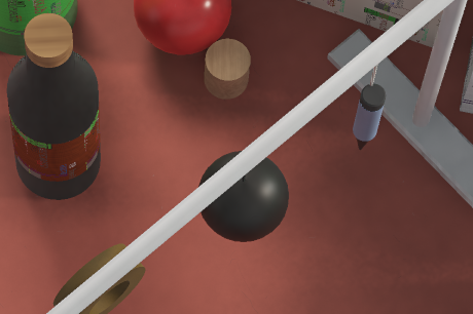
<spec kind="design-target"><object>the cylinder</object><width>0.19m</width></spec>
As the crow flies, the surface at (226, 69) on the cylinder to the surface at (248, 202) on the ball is 0.24m.
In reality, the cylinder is 0.03m wide.
